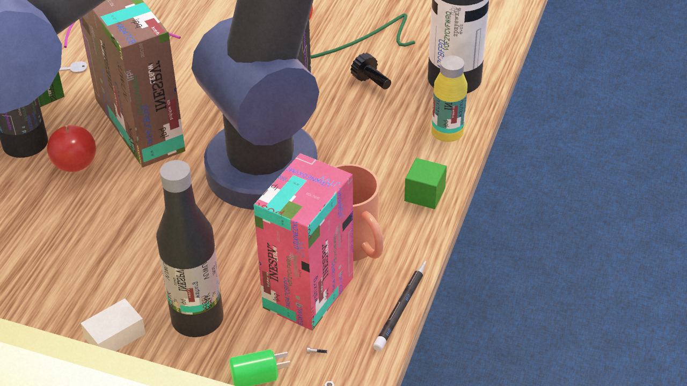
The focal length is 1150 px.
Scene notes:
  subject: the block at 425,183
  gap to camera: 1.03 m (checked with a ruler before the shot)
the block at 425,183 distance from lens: 1.03 m
